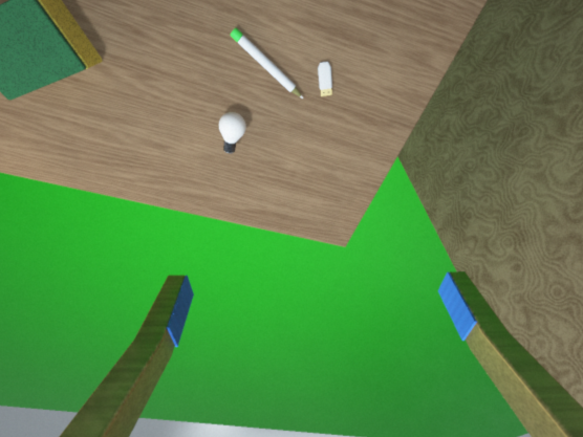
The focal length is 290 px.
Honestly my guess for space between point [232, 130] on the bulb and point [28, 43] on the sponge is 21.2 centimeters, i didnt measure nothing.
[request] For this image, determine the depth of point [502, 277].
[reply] 51.2 centimeters.
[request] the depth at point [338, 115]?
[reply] 39.6 centimeters.
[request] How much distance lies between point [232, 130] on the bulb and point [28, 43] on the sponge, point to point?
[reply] 22.3 centimeters.
